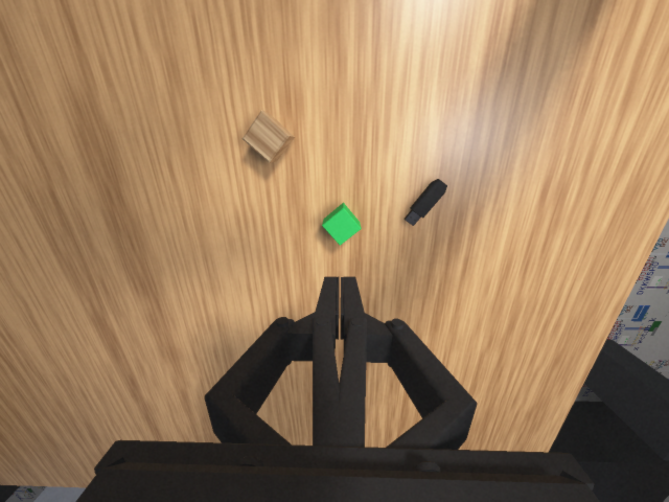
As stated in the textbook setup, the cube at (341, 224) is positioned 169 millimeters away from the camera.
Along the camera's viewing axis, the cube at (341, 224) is 169 millimeters out.
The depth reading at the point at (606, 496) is 761 millimeters.
